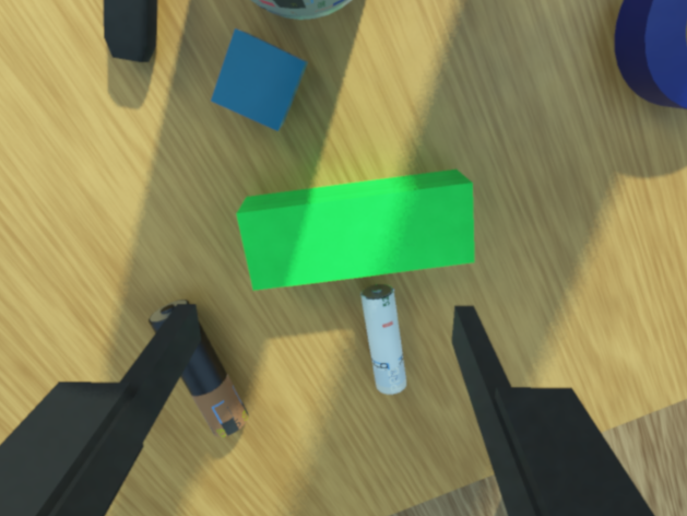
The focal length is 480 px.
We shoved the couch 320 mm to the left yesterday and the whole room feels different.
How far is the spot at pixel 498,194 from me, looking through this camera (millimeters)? 201 mm.
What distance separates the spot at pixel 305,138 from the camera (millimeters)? 190 mm.
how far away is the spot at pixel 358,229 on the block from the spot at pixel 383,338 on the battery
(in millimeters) 56 mm.
